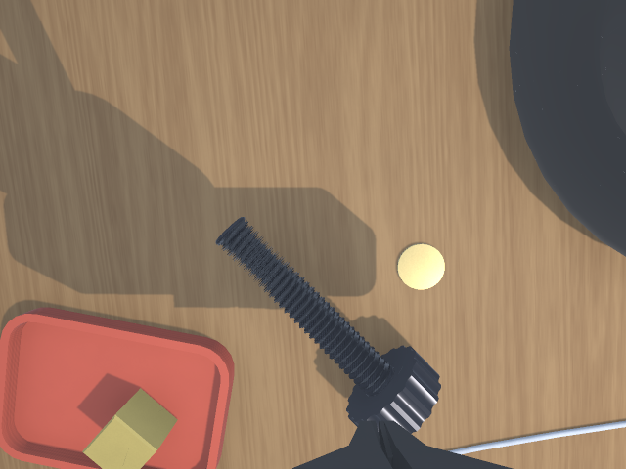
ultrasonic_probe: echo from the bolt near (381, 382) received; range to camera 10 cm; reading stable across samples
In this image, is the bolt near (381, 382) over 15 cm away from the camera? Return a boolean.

false

